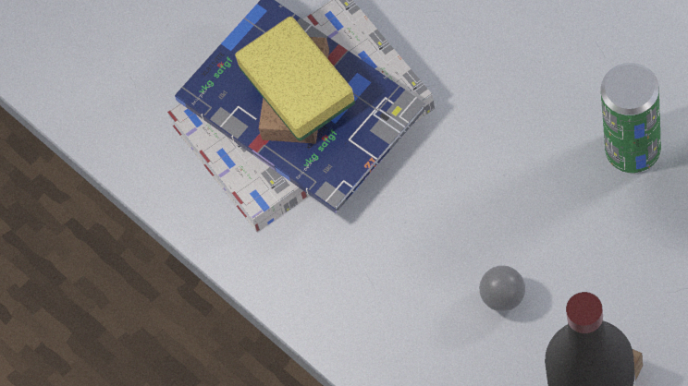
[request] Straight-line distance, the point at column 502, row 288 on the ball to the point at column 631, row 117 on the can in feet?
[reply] 0.6 ft.
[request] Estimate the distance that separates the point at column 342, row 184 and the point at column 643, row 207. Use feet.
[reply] 0.9 ft.
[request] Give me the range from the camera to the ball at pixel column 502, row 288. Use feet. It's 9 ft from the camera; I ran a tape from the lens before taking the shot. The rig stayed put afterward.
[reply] 9 ft.
